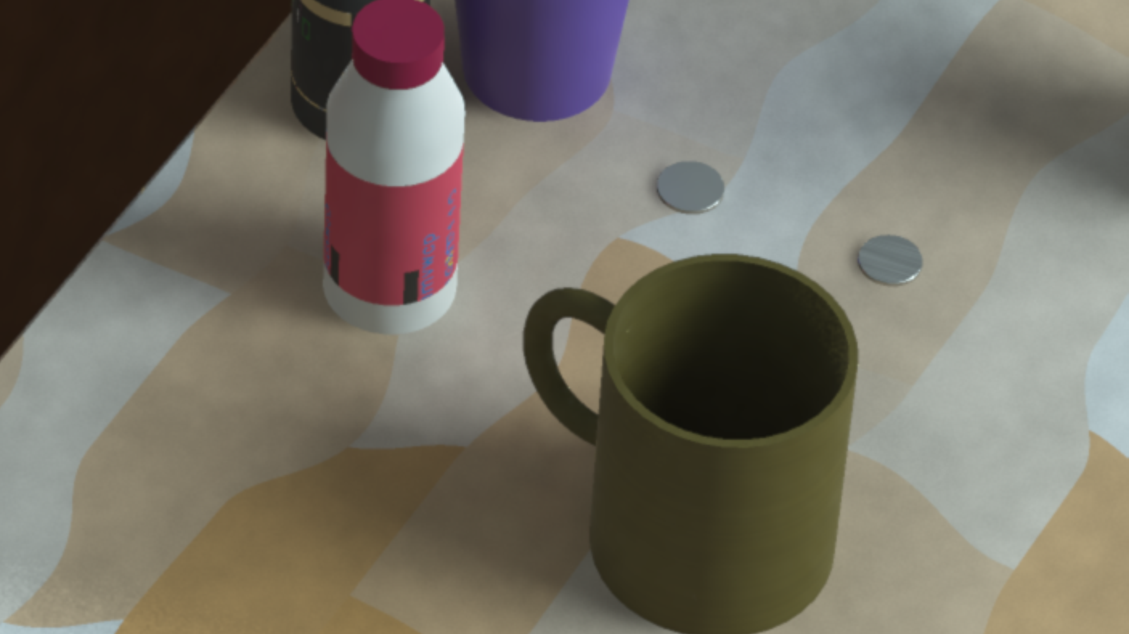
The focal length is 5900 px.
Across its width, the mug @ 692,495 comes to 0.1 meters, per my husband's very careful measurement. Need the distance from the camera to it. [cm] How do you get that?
Actual size = 10.0 cm (your figure)
Edges: (595, 475), (851, 414)
Apparent size = sqrt((851 - 595)**2 + (475 - 414)**2) = 263 px
Distance = focal length * actual size / apparent size = 5900 * 10.0 / 263 = 224.3 cm
